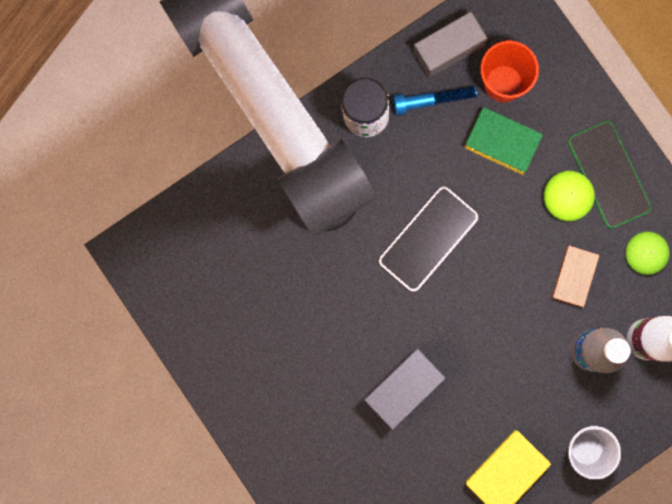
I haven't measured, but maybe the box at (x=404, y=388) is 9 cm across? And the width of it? ~5 cm.
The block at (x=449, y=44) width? ~5 cm.
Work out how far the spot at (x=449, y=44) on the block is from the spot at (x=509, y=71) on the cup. ~11 cm.
